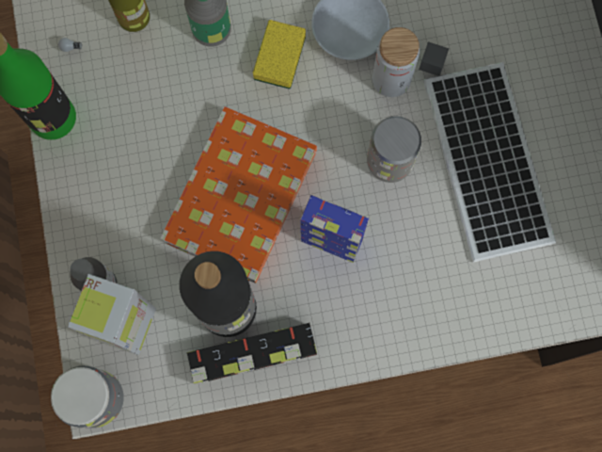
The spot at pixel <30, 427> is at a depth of 217 centimetres.
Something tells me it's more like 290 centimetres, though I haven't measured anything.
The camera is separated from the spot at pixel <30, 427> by 217 centimetres.
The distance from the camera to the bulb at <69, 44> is 152 centimetres.
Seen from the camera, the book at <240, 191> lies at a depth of 146 centimetres.
